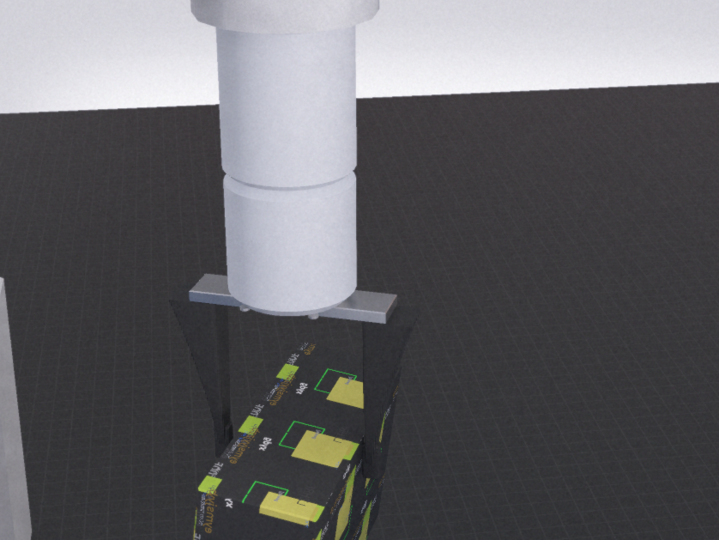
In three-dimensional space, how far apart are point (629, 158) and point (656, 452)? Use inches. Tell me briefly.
That's roughly 61.8in.
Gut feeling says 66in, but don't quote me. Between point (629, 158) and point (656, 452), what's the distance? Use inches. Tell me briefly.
~61.8in
